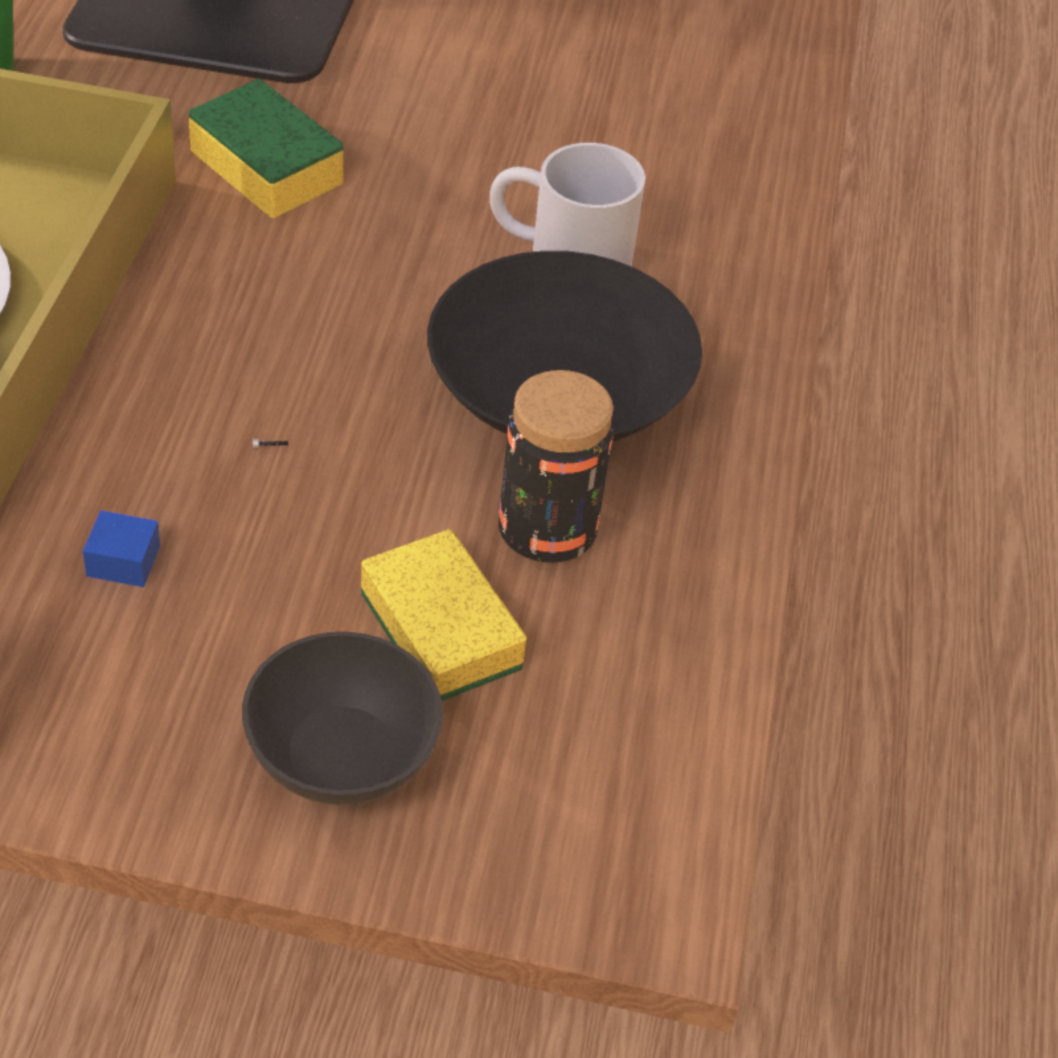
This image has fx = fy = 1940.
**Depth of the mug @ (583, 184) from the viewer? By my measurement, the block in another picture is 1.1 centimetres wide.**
138.5 centimetres, roughly.

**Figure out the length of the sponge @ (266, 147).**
11.3 centimetres.

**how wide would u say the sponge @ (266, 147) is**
The sponge @ (266, 147): about 7.8 centimetres.

